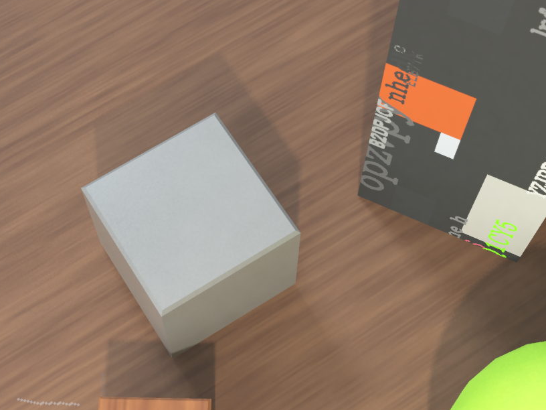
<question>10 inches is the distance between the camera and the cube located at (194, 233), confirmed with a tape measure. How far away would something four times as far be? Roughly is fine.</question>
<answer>Going by the figure you gave, it's 40 inches.</answer>
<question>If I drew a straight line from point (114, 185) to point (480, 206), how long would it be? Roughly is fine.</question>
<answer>4 inches</answer>
